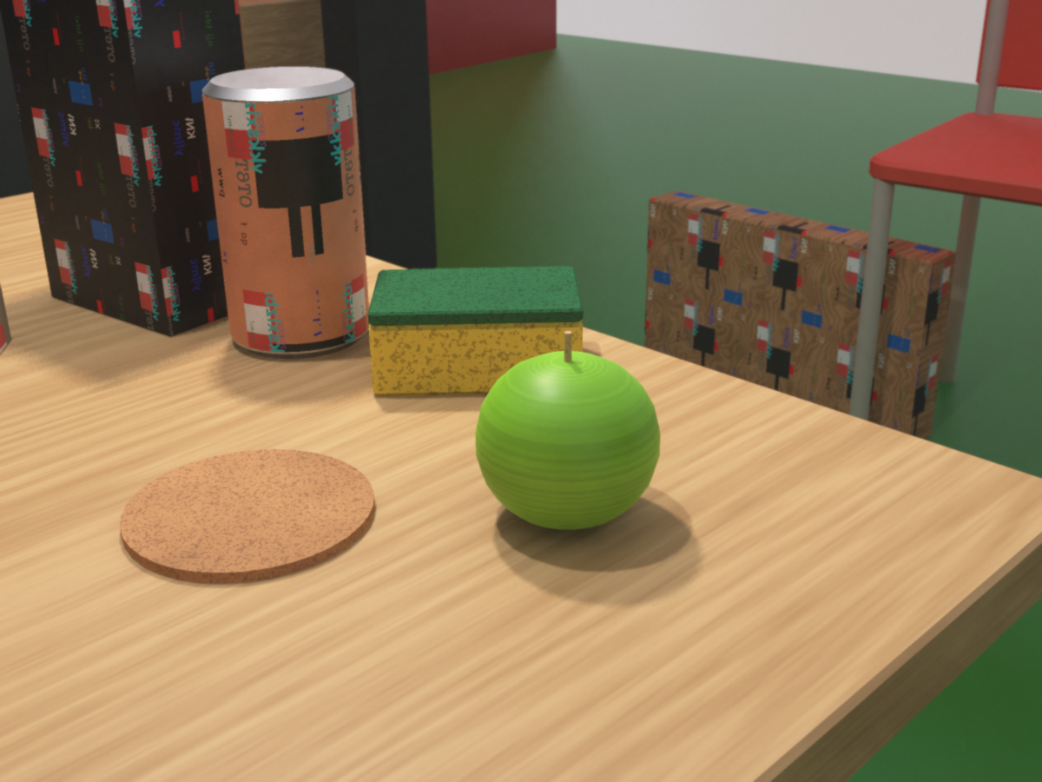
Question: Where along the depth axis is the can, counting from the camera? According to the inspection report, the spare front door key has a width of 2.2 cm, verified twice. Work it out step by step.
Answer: Actual span ≈ 6.4 cm
Edges: (217, 217), (362, 207)
Span in pixels = √((362 - 217)² + (217 - 207)²) = 145 px
Focal length ≈ 1210 px
Distance from the camera = focal length · actual span / span in pixels = 1210 · 6.4 / 145 = 53.4 cm
